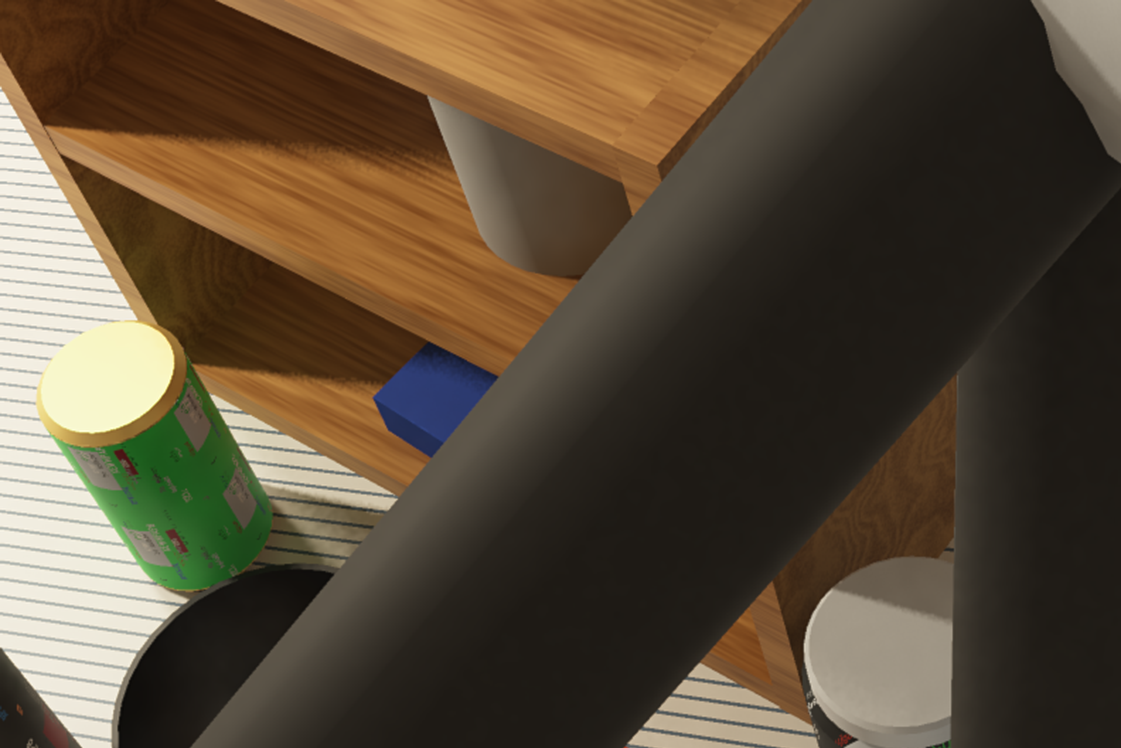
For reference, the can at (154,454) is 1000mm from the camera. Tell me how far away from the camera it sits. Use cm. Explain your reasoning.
Depth: about 100.0 cm, as given
Answer: 100.0 cm
